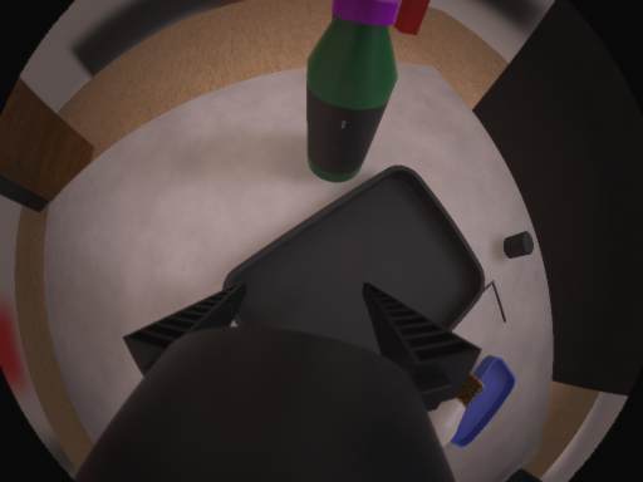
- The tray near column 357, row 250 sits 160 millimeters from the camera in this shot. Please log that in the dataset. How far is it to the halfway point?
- 80 millimeters
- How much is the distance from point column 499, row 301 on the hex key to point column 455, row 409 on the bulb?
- 115 millimeters
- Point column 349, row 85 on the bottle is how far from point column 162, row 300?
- 204 millimeters
